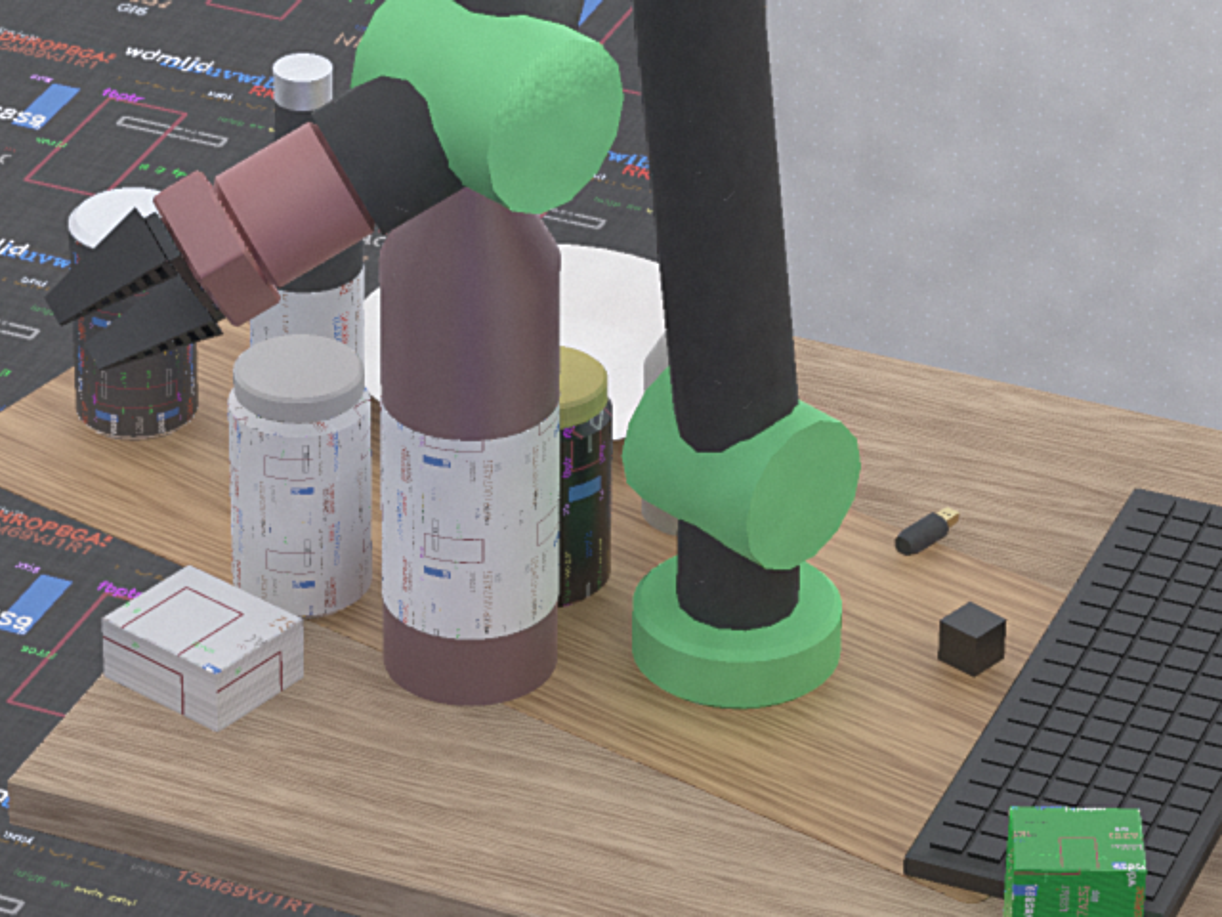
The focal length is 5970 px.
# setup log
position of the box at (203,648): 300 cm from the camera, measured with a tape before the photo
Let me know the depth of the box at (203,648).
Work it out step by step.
Distance from the camera = 300.0 cm, as given
So the depth is 300.0 cm.
